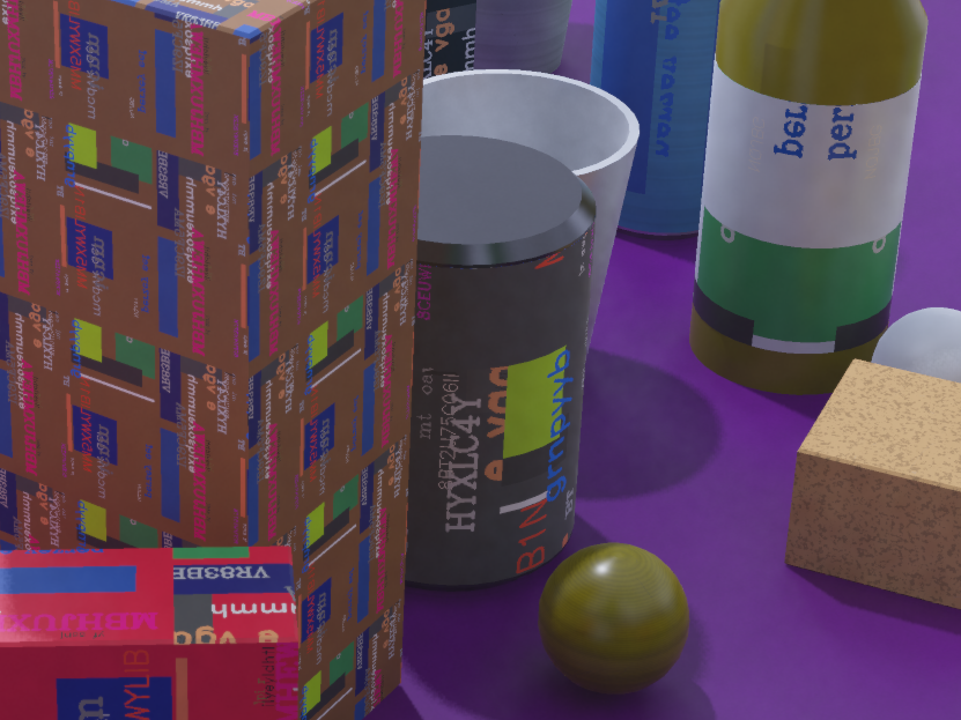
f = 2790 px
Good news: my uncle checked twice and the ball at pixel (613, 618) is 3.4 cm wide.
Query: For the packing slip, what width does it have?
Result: 3.4 cm
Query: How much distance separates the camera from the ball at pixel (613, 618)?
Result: roughly 62.5 cm
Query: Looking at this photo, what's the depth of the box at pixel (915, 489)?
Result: roughly 66.6 cm
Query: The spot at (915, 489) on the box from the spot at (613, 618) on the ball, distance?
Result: roughly 9.1 cm
